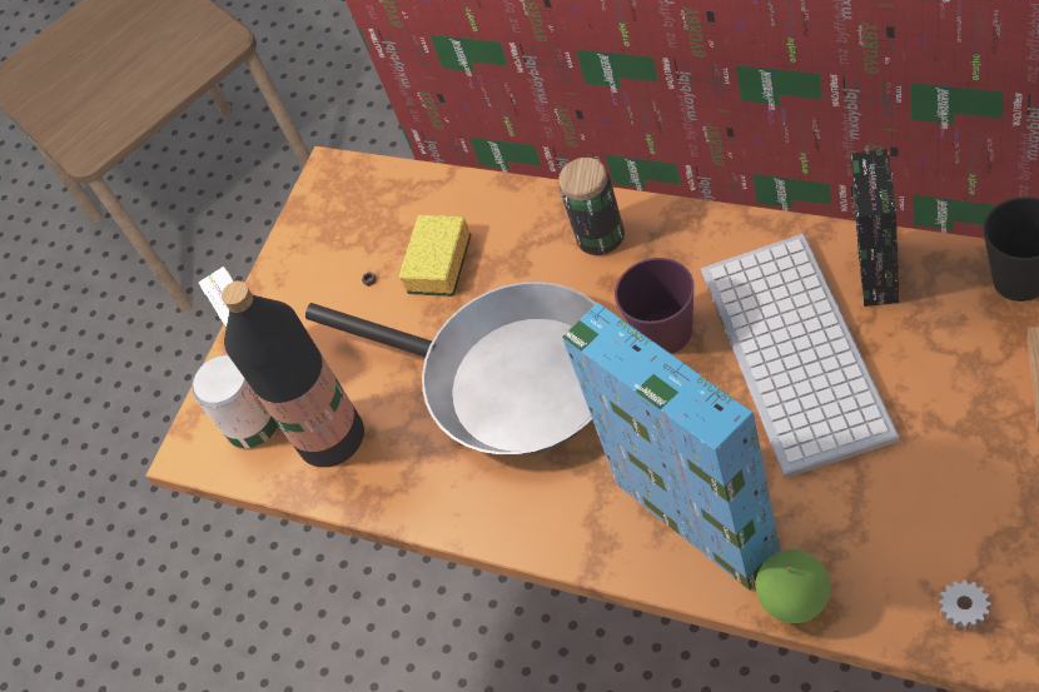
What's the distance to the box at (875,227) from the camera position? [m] 1.62 meters
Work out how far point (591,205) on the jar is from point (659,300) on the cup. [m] 0.14 meters
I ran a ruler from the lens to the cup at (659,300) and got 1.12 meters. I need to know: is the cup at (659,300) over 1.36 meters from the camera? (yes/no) no
